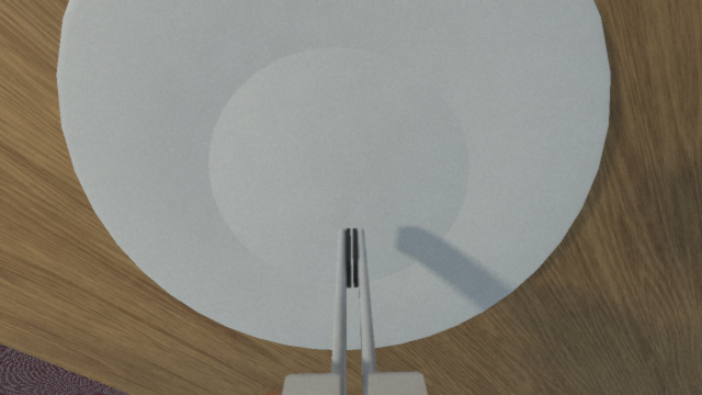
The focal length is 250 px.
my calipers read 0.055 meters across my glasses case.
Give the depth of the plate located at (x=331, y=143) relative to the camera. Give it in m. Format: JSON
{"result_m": 0.134}
